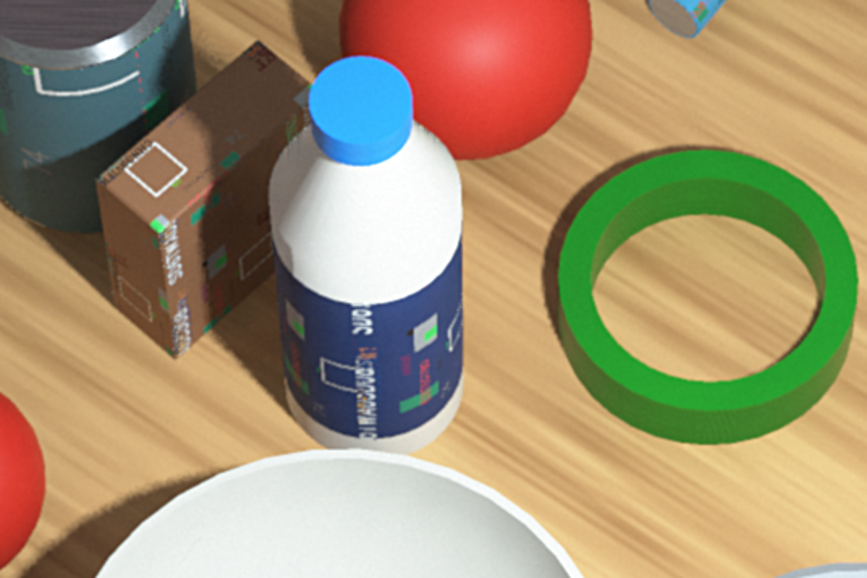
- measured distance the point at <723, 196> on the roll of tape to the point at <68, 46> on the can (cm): 23
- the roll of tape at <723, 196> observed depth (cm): 149
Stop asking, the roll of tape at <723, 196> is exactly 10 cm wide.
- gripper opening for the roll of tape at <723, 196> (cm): 10
